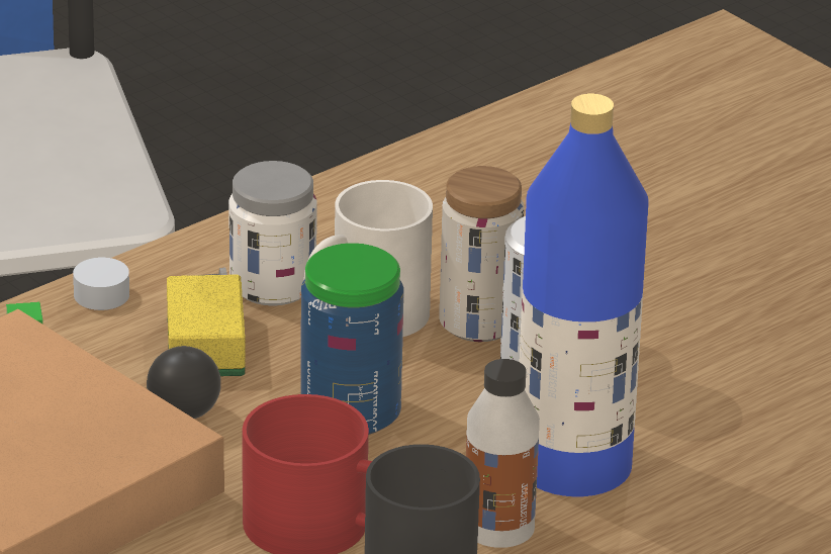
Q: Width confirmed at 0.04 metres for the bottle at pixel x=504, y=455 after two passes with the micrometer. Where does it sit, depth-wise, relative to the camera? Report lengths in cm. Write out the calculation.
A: Real size = 4.0 cm (given)
Opposite edges: (466, 451), (537, 454)
Size in pixels = √((537 − 466)² + (454 − 451)²) = 71 px
Focal length ≈ 4010 px
Depth = focal length × real size / size in pixels = 4010 × 4.0 / 71 = 225.9 cm
